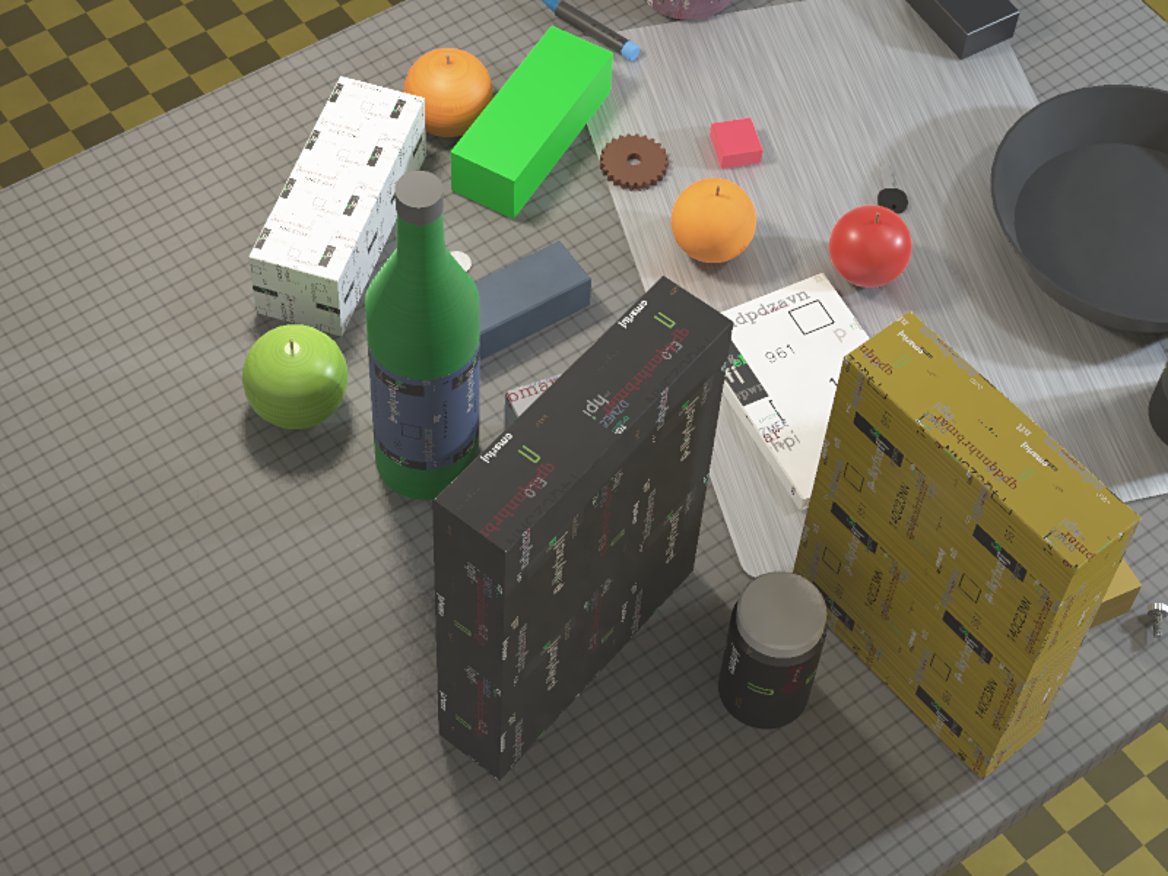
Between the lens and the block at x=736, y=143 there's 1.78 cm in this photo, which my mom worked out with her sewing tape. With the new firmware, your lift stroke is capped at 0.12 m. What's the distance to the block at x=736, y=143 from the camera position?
1.78 cm can't be right. It looks like about 1.78 m.
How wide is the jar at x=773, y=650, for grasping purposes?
Approximately 0.06 m.
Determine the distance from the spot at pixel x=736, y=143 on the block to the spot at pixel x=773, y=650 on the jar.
Approximately 0.52 m.
